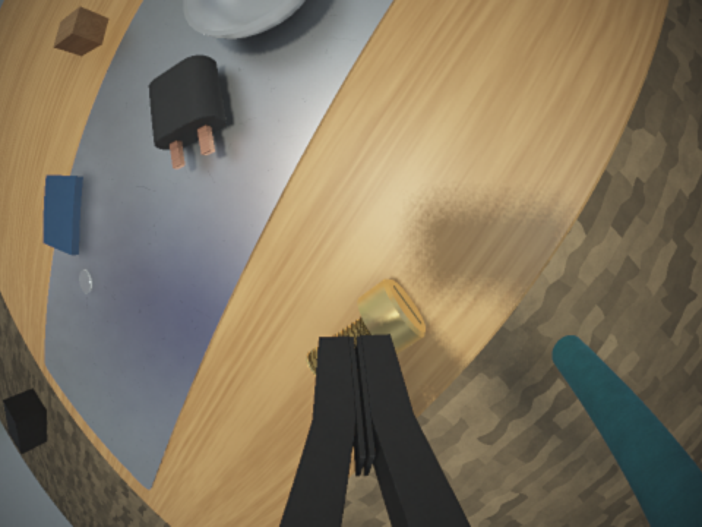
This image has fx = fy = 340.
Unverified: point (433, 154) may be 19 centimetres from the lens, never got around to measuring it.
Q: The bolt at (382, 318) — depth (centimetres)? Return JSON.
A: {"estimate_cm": 13.2}
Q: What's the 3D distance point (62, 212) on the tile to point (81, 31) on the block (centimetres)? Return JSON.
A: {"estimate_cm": 16.1}
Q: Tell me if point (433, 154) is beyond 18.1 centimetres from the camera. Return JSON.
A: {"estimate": false}
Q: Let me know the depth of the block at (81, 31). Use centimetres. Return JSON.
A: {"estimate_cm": 16.8}
